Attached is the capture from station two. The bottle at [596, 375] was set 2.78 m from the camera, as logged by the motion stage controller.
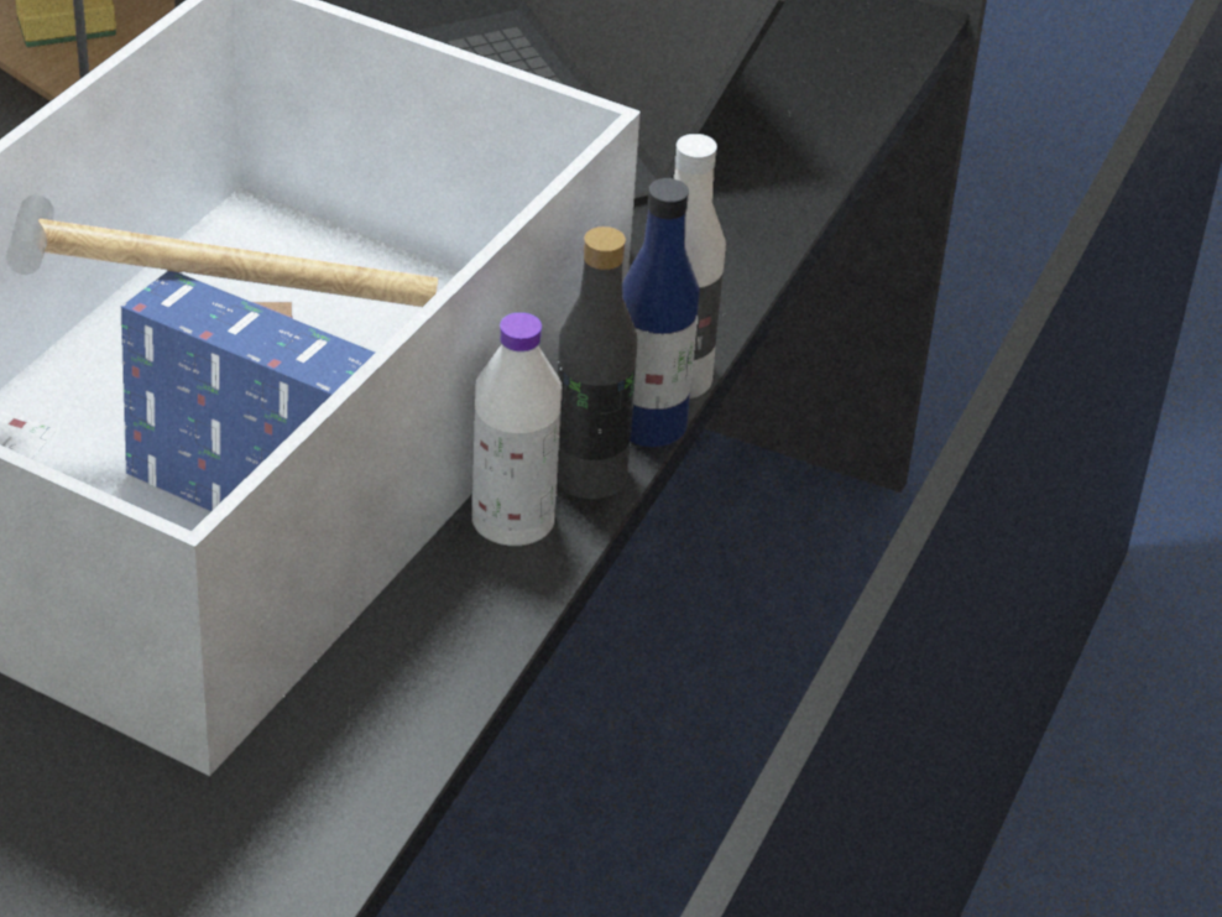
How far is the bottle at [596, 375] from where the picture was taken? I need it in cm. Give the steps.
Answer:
Depth = 278.0 cm (as stated)
So the depth is 278.0 cm.
